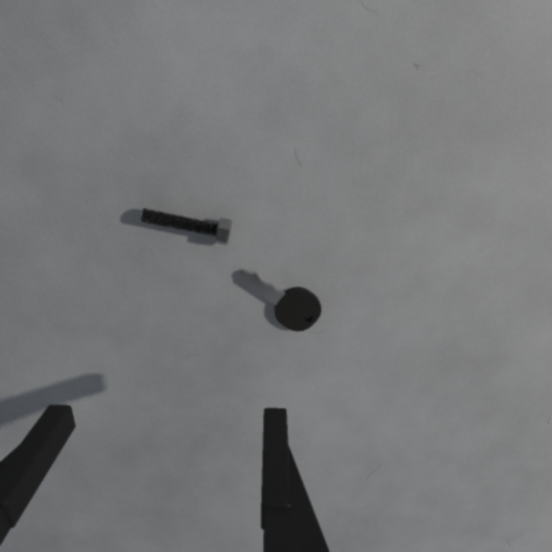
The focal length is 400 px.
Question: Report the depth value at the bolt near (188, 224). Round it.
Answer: The bolt near (188, 224) sits about 16 cm away.

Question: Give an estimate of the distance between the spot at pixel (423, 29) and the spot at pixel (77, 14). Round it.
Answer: Roughly 12 cm.

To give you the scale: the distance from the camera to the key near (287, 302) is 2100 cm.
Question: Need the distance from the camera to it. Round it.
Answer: About 17 cm, going by the photo. Is 2100 cm a typo?

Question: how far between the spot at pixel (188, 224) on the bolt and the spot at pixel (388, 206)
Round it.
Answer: Straight line: 8 cm.

